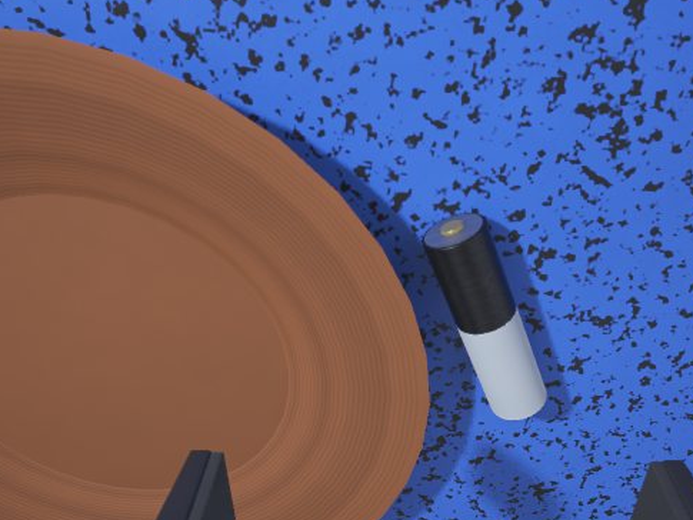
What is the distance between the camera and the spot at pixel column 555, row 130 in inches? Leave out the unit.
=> 5.9
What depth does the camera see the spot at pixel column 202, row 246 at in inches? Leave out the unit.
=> 6.8
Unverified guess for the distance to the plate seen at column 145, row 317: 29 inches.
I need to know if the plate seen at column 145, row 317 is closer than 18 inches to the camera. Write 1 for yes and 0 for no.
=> 1
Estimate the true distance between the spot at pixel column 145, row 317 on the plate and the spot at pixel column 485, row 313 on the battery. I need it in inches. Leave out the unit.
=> 4.1
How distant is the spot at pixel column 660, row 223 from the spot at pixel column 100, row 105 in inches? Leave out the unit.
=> 5.9
